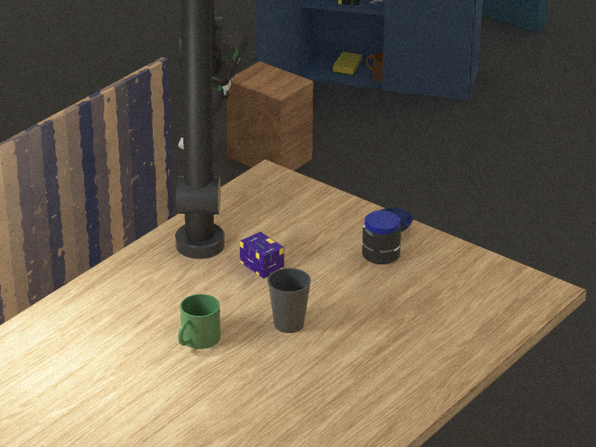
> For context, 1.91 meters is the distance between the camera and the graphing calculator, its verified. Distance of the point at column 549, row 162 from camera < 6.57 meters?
Yes
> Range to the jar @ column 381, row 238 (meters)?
About 3.77 meters
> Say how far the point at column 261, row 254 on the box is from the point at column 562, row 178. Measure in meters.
About 1.86 meters
